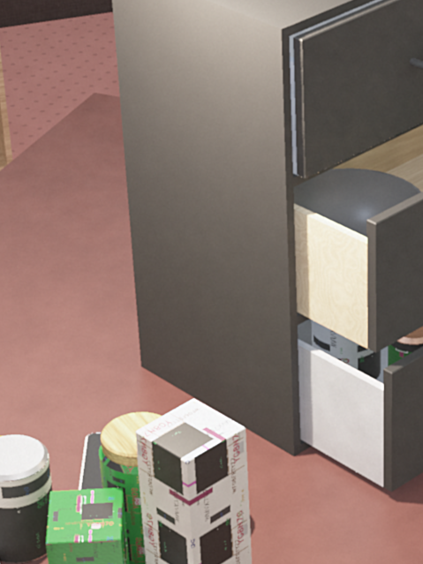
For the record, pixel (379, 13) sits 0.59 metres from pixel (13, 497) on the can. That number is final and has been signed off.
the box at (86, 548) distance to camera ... 1.79 metres
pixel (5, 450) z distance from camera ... 1.93 metres
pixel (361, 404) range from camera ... 1.99 metres
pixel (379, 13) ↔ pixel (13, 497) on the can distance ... 0.59 metres
